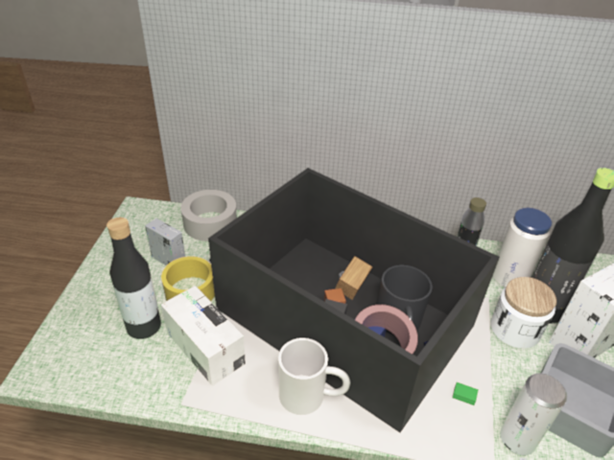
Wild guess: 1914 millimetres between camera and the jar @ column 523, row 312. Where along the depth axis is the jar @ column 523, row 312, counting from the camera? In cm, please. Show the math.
True size ≈ 8.4 cm
Edge pixels: (499, 300), (547, 324)
Apparent size = √((547 - 499)² + (324 - 300)²) = 54 px
Focal length ≈ 540 px
Distance = focal length · true size / apparent size = 540 · 8.4 / 54 = 84.0 cm
